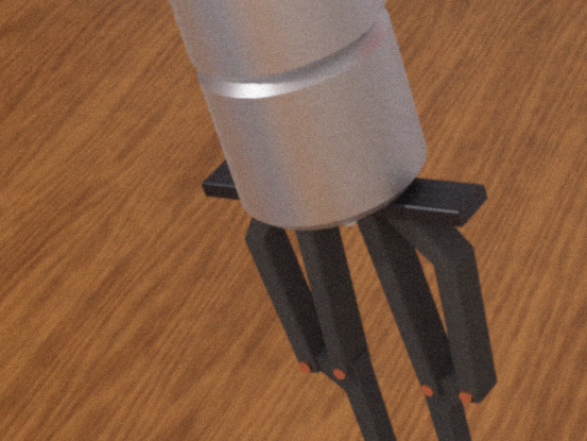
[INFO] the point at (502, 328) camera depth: 2223mm
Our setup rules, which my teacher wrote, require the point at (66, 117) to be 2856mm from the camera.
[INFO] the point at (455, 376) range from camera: 662mm
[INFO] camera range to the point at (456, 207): 610mm
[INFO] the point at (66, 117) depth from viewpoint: 2721mm
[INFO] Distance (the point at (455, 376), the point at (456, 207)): 77mm
